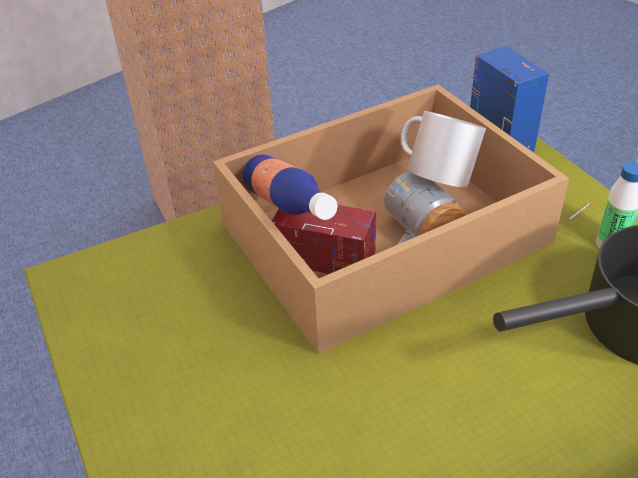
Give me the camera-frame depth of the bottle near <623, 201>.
Relative to the camera, the bottle near <623, 201> sits at a depth of 39.1 in.

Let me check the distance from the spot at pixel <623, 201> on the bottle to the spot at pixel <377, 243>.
The spot at pixel <623, 201> on the bottle and the spot at pixel <377, 243> are 13.7 in apart.

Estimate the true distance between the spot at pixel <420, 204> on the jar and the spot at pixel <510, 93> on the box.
The spot at pixel <420, 204> on the jar and the spot at pixel <510, 93> on the box are 9.9 in apart.

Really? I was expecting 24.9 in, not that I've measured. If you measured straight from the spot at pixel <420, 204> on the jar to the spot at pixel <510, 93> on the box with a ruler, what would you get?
Taking depth into account, the spot at pixel <420, 204> on the jar and the spot at pixel <510, 93> on the box are 9.9 in apart.

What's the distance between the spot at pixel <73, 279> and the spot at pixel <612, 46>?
The distance from the spot at pixel <73, 279> to the spot at pixel <612, 46> is 121.9 in.

